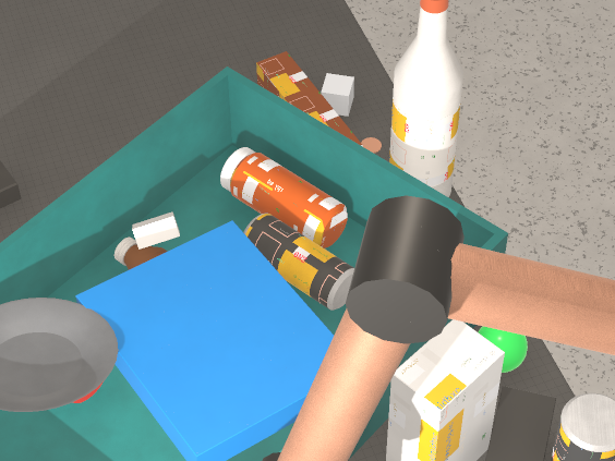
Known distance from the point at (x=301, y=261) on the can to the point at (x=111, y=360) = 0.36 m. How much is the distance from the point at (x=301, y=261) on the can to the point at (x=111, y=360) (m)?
0.36 m, going by the figure you gave.
